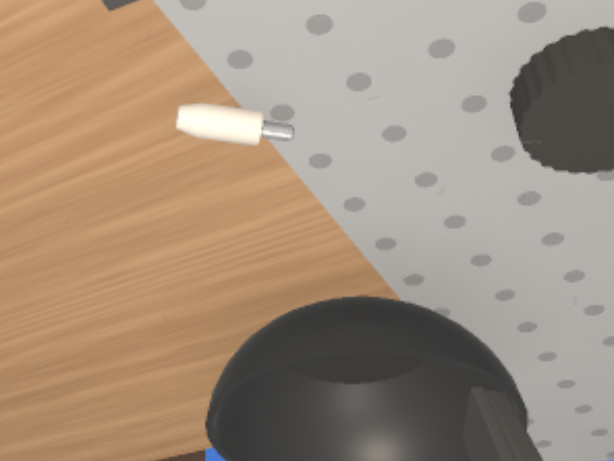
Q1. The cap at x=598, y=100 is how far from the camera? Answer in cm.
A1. 27.7

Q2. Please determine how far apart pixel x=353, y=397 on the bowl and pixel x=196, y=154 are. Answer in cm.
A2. 16.4

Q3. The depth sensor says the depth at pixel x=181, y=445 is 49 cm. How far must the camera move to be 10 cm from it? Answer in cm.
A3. 39

